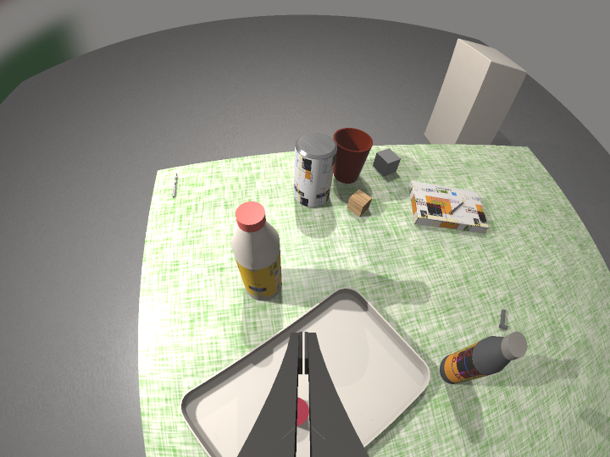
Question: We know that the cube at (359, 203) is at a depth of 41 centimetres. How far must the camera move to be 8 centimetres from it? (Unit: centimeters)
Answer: 33

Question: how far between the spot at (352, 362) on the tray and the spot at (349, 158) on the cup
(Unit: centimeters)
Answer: 28.2

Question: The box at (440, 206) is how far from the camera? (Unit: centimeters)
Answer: 42.7

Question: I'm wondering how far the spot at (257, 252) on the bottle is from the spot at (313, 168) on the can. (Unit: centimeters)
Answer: 15.7

